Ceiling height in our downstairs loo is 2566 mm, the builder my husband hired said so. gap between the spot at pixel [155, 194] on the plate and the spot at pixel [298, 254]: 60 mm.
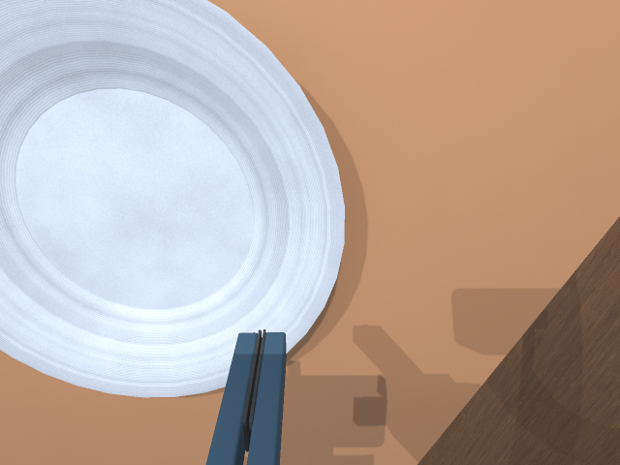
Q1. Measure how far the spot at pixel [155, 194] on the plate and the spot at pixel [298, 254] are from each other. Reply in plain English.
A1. 60 mm, going by the figure you gave.

